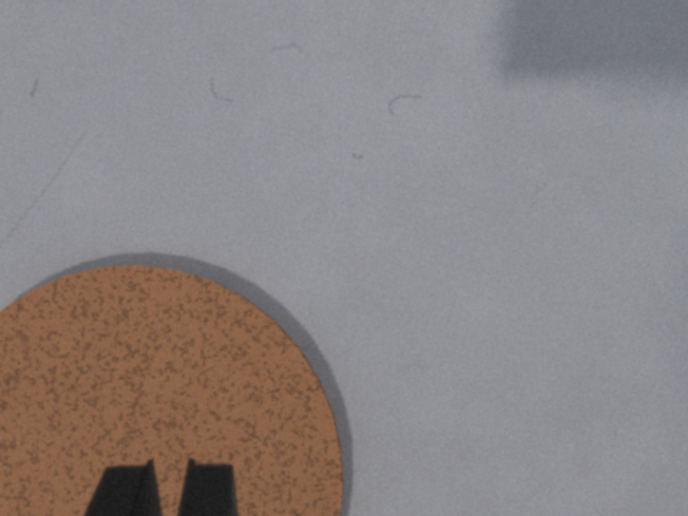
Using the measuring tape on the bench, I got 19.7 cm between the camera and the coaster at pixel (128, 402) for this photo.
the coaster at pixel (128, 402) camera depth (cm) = 19.7
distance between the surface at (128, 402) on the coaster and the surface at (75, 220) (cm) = 4.4
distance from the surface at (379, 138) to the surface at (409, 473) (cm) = 7.6
